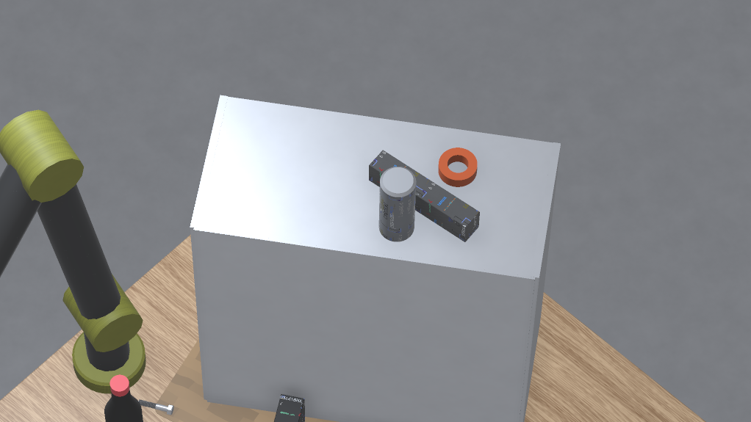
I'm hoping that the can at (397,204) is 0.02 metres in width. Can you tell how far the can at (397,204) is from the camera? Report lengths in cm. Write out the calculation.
Actual span ~ 5.2 cm
Opposite edges: (379, 204), (414, 204)
Apparent span = 414 - 379 = 35 px
Focal length ~ 3060 px
Distance from the camera = focal length * actual span / apparent span = 3060 * 5.2 / 35 = 454.6 cm
